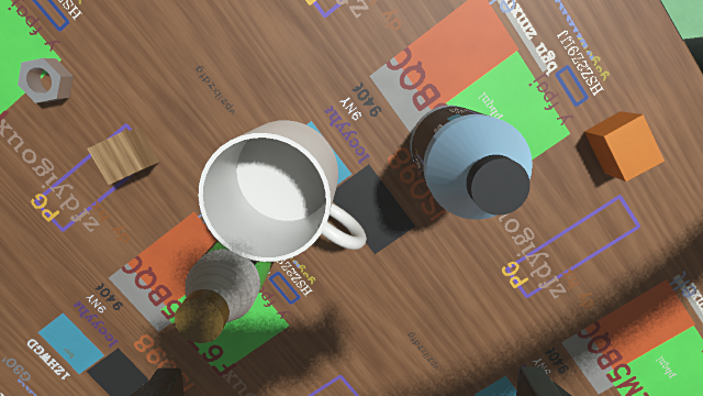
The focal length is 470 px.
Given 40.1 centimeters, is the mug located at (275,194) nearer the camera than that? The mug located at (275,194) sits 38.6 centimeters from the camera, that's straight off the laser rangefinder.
yes
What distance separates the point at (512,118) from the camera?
36.9 centimeters
